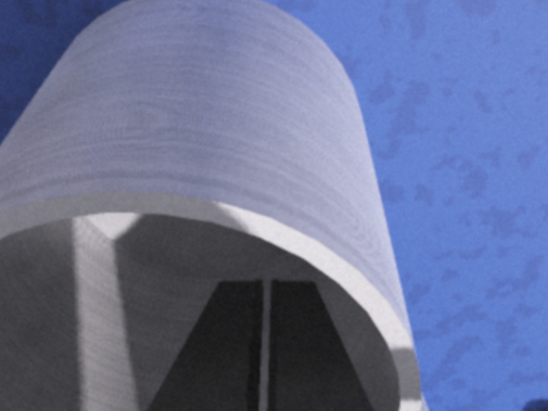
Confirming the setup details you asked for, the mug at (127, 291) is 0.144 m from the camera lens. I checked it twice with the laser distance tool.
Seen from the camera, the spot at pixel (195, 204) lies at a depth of 0.069 m.
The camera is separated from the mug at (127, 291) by 0.144 m.
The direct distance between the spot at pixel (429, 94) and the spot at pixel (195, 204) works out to 0.081 m.
